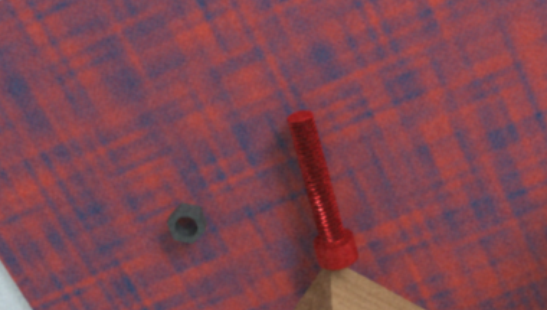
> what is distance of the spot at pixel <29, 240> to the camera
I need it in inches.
13.8
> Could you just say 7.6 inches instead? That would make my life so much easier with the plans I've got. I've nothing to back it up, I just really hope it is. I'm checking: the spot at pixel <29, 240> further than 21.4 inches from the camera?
Nope
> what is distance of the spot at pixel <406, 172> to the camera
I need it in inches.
13.1
